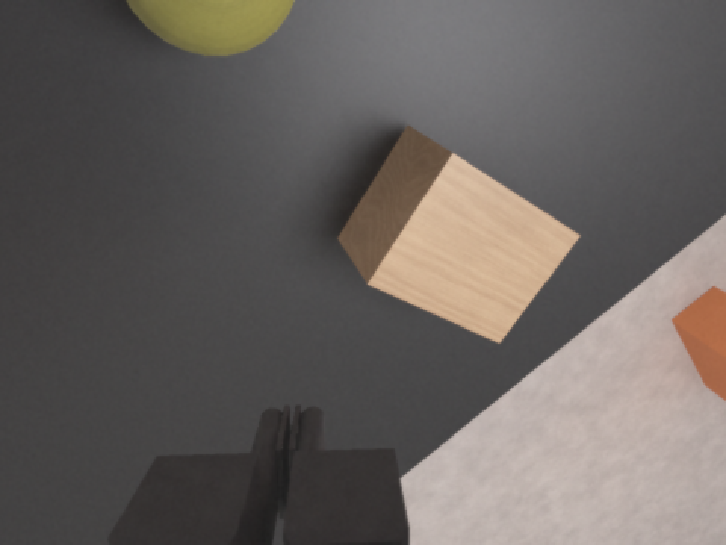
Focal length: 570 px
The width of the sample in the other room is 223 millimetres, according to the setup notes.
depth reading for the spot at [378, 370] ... 232 millimetres
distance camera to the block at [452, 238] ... 171 millimetres
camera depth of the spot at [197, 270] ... 188 millimetres
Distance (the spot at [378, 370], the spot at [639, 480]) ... 2071 millimetres
